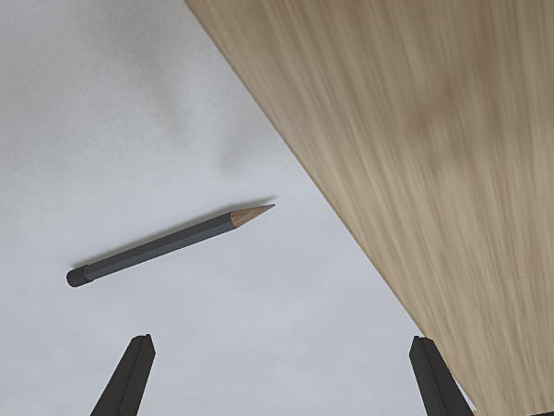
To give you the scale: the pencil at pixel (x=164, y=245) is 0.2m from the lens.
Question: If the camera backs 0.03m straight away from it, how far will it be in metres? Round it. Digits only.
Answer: 0.23

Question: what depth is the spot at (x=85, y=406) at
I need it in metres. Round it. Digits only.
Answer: 0.31

